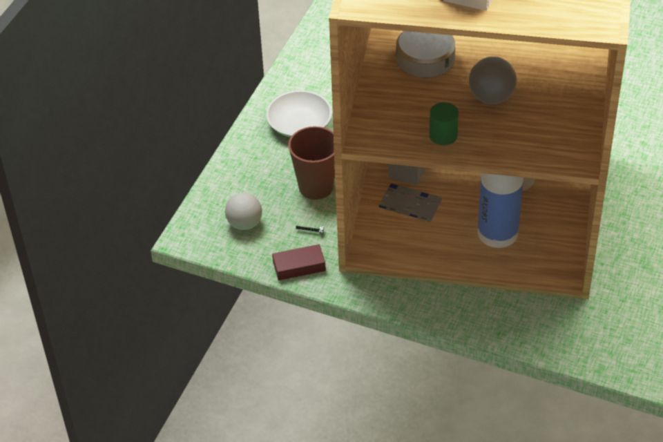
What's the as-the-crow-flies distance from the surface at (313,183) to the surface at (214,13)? 2.2 feet or so.
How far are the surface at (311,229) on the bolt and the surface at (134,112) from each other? Estimated: 1.7 feet.
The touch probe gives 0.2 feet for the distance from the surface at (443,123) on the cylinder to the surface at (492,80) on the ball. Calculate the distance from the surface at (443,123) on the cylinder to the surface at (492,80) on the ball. It's 0.2 feet, as stated.
